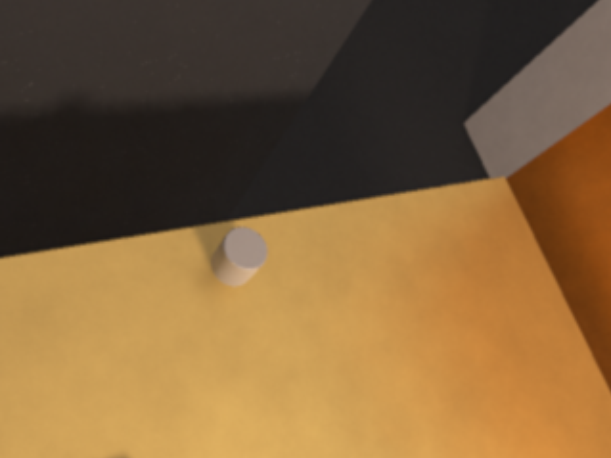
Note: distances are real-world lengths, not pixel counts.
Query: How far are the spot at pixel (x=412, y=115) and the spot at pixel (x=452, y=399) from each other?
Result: 1723 millimeters
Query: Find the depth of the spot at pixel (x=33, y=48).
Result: 611 millimeters
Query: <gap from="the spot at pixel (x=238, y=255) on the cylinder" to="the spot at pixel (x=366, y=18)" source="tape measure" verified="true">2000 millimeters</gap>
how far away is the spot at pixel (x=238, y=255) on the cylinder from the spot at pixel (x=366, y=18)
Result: 2000 millimeters
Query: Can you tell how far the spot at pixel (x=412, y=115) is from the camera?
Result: 2094 millimeters
